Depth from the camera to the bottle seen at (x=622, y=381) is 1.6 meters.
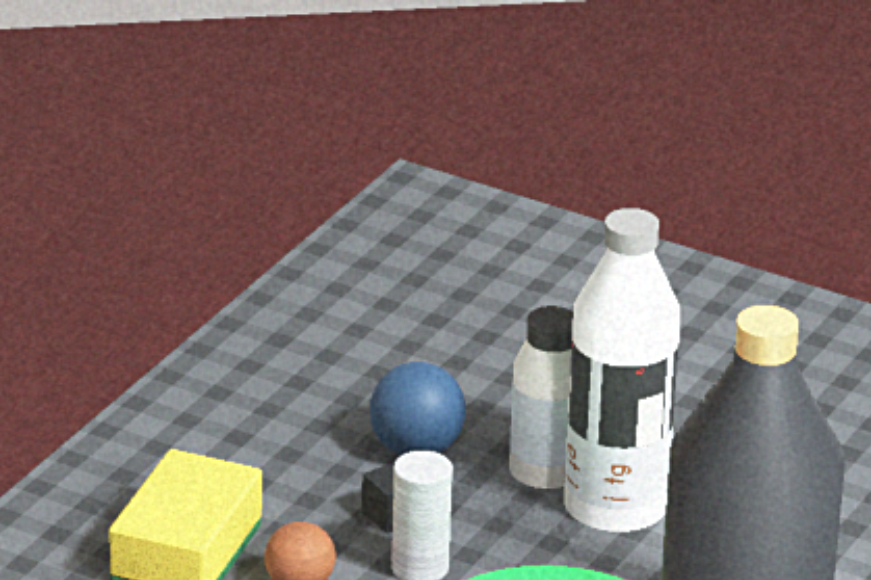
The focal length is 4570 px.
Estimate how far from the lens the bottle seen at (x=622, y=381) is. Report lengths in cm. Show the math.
Distance from the camera = 160.0 cm (from the question)
So the depth is 160.0 cm.
